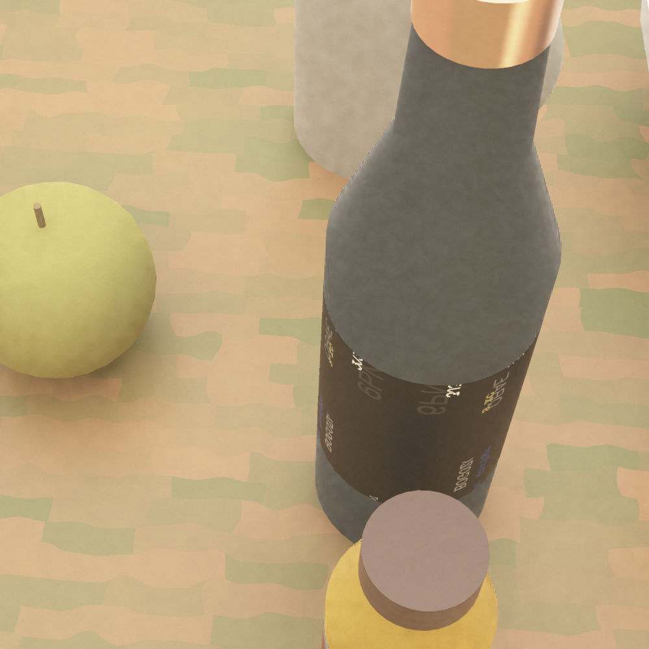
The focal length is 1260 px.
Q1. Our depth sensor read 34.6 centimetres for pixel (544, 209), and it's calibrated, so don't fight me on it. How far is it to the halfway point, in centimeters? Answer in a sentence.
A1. That comes to 17.3 centimetres.

